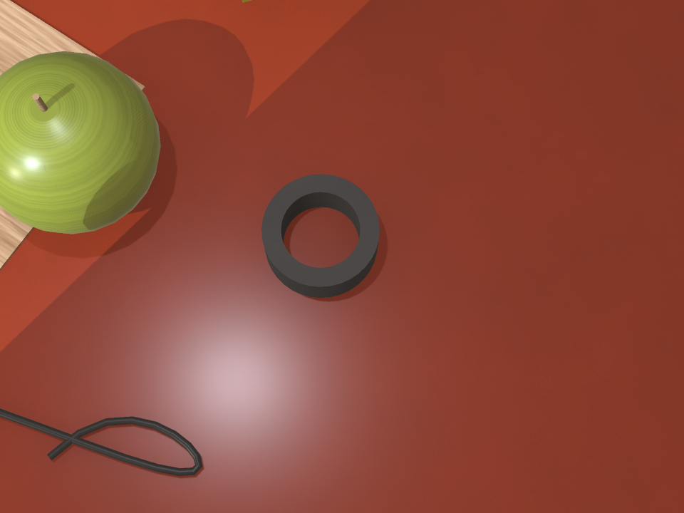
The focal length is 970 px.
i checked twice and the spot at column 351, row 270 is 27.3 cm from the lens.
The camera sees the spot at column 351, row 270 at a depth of 27.3 cm.
